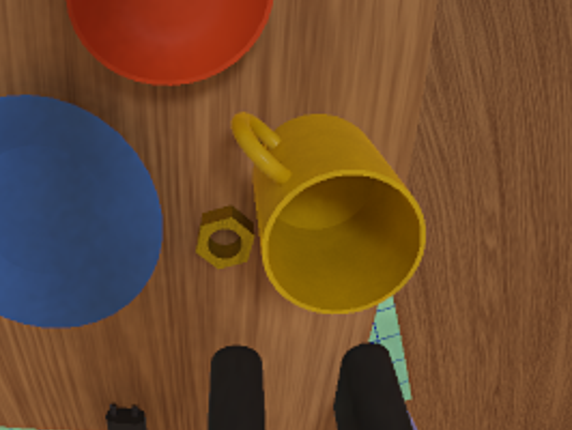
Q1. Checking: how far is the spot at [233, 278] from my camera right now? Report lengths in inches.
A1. About 15.3 inches.

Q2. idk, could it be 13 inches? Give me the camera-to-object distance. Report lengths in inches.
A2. About 15.3 inches.

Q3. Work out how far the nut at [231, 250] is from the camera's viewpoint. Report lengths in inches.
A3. About 14.4 inches.

